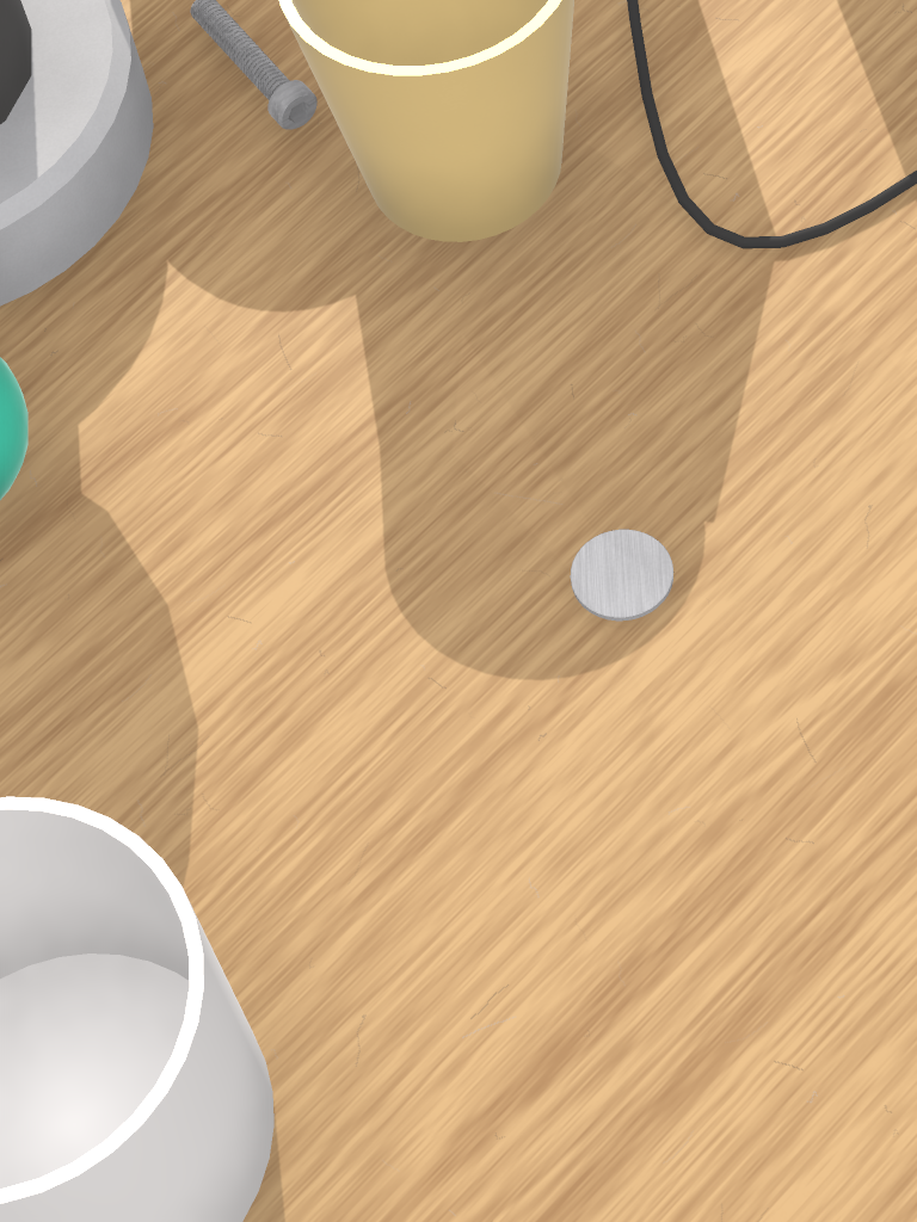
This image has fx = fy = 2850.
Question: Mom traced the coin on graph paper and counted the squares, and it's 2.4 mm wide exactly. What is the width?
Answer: Roughly 2.4 centimetres. The 2.4 mm figure must have the wrong number or unit.

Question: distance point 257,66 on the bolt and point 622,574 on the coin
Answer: about 18.8 centimetres

